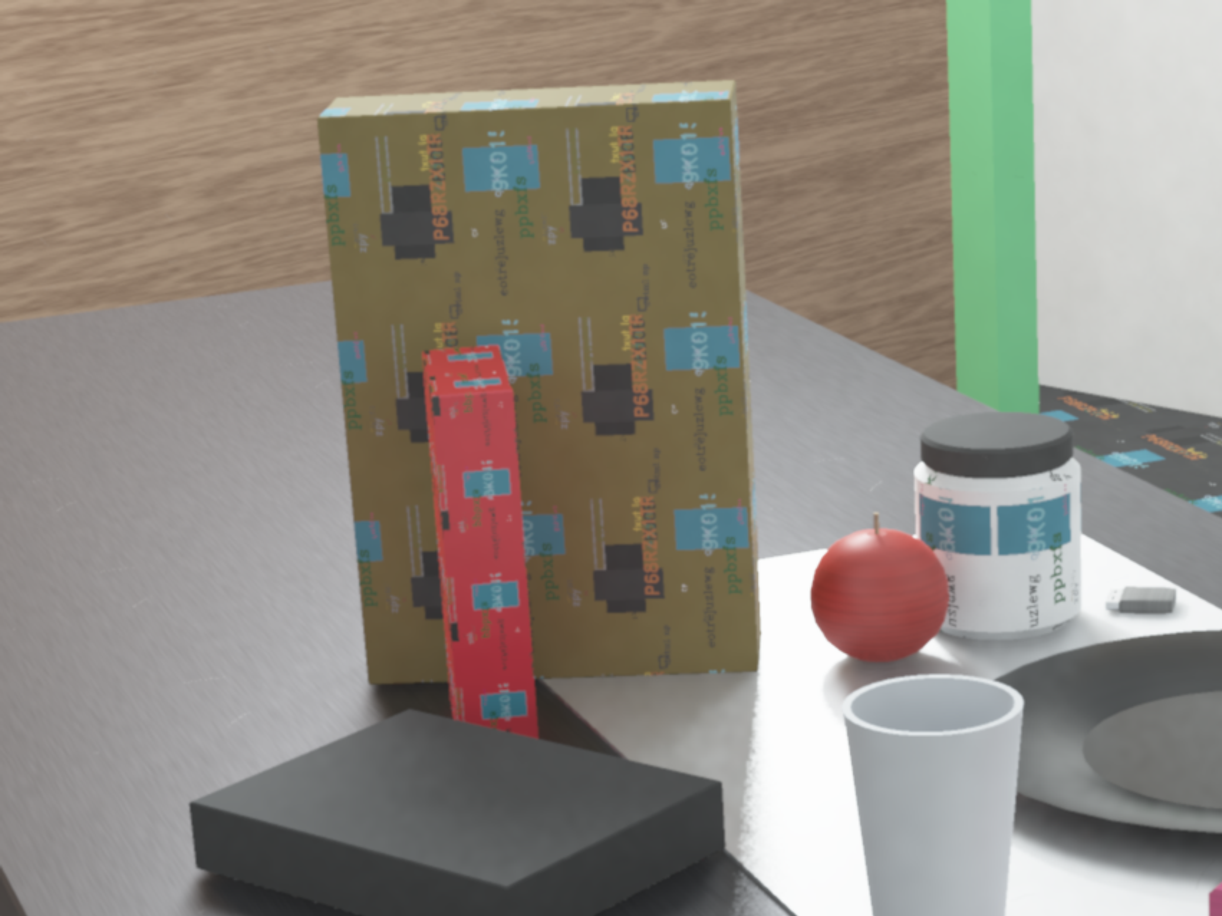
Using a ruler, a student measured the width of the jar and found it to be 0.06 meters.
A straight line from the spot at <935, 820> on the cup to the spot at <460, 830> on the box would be 0.17 meters long.
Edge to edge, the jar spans 0.06 meters.
